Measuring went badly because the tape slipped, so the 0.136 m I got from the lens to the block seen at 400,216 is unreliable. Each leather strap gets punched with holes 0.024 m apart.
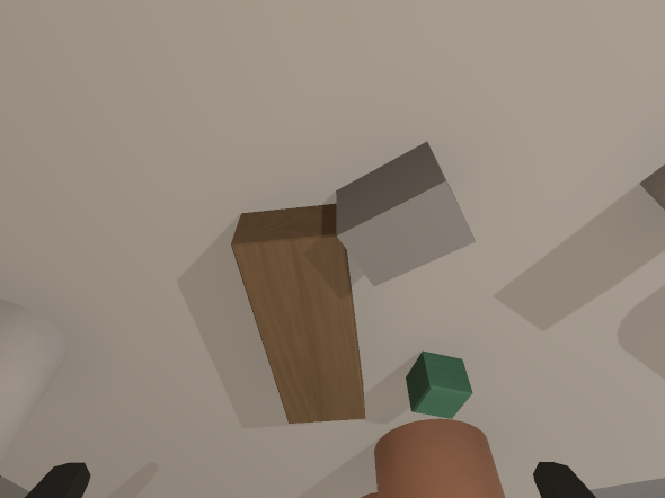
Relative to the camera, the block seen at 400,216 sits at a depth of 0.15 m.
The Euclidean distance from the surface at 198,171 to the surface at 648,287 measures 0.227 m.
